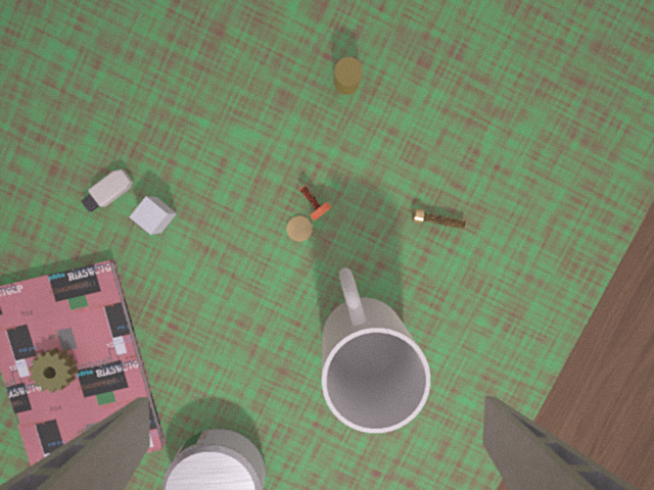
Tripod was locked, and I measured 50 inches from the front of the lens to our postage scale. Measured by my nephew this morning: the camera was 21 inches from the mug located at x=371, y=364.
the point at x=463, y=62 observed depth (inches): 20
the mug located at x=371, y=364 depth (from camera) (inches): 21
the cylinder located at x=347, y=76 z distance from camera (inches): 18.5
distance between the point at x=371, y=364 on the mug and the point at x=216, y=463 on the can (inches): 8.5
